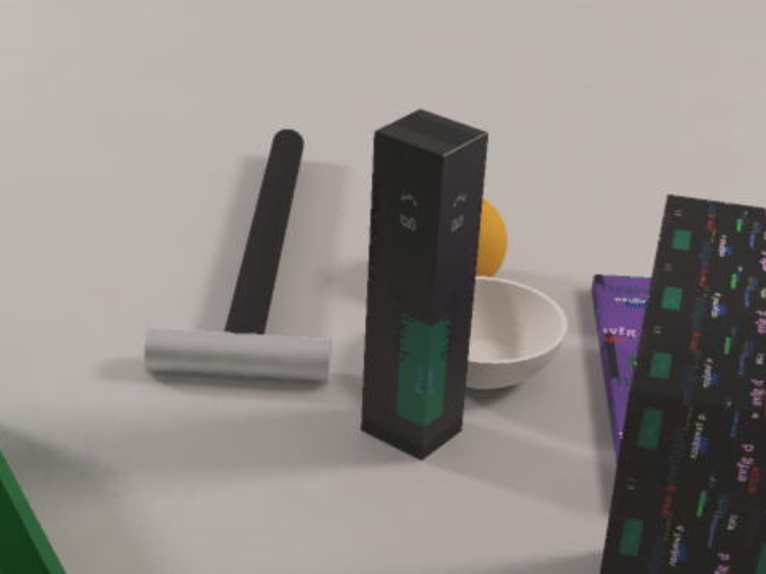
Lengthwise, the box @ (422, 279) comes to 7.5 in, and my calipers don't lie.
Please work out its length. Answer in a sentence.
The span of the box @ (422, 279) along its longest direction is 7.5 in.
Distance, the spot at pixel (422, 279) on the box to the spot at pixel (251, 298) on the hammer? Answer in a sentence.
The distance from the spot at pixel (422, 279) on the box to the spot at pixel (251, 298) on the hammer is 7.1 in.
